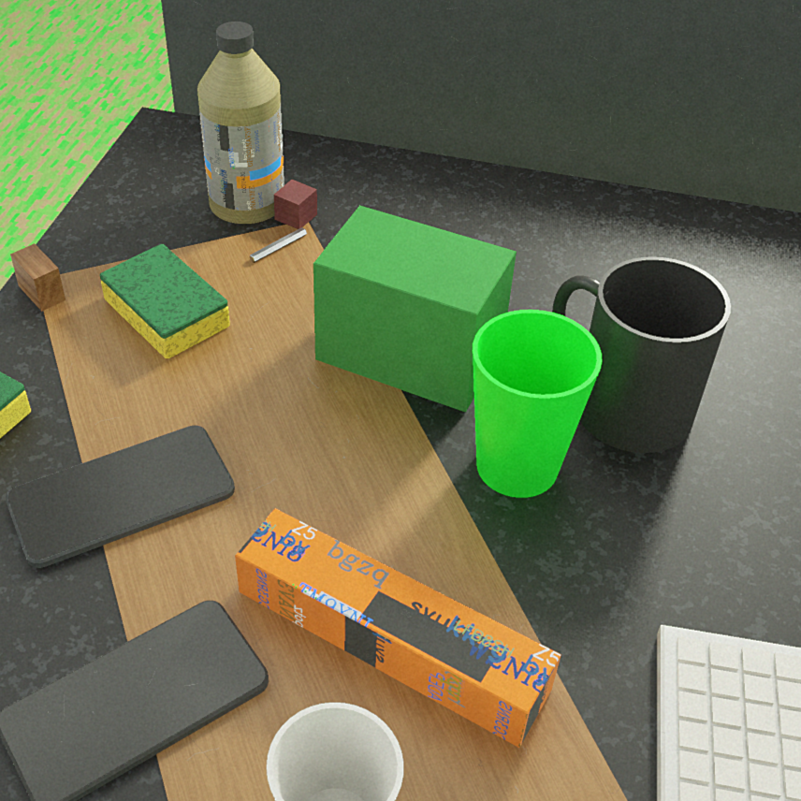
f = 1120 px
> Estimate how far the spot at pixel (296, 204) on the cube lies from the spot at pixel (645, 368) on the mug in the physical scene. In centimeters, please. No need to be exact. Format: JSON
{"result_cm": 36}
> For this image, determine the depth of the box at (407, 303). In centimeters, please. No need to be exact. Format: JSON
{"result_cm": 80}
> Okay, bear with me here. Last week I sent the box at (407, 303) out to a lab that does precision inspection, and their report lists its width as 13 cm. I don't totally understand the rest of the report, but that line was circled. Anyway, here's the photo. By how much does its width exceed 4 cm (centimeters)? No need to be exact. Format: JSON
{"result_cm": 9}
